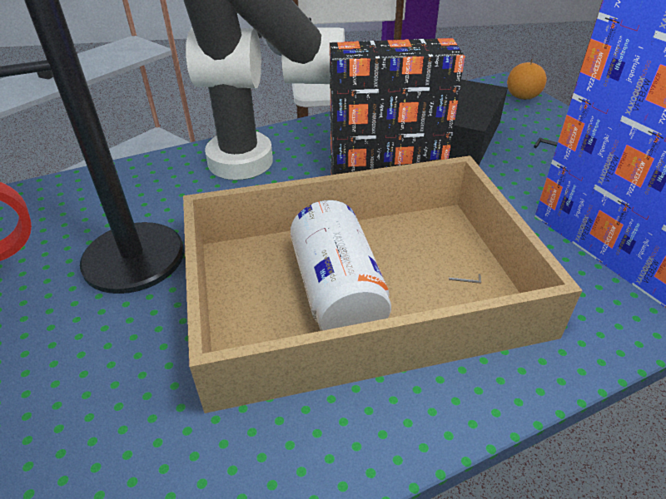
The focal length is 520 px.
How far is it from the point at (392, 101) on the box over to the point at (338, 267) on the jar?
They're about 252 millimetres apart.
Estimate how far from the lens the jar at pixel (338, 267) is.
The jar at pixel (338, 267) sits about 523 millimetres away.
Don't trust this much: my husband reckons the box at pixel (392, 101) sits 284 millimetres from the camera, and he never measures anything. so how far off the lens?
653 millimetres.
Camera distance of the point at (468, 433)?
I'd say 478 millimetres.
